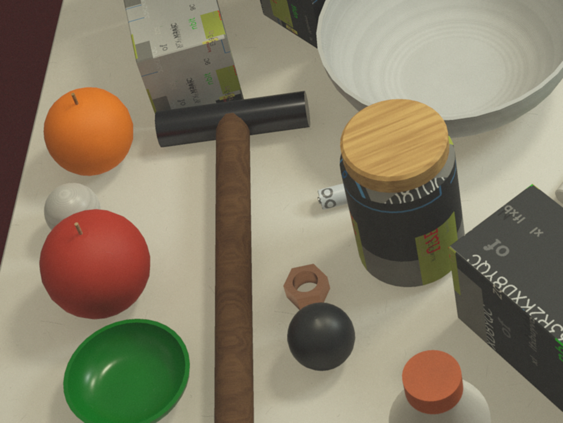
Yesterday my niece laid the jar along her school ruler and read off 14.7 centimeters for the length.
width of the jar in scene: 8.1 centimeters
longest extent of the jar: 14.7 centimeters
